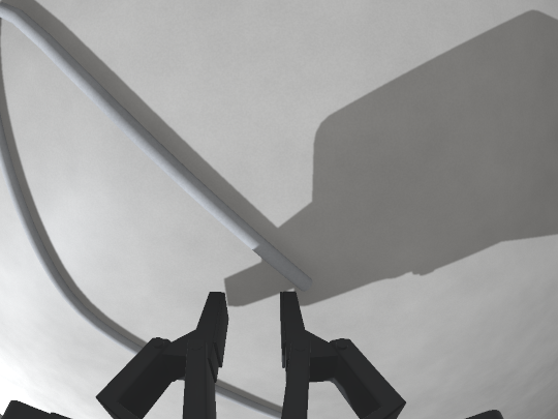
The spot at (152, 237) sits 127 millimeters from the camera.
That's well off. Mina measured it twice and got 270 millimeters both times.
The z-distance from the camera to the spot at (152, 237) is 270 millimeters.
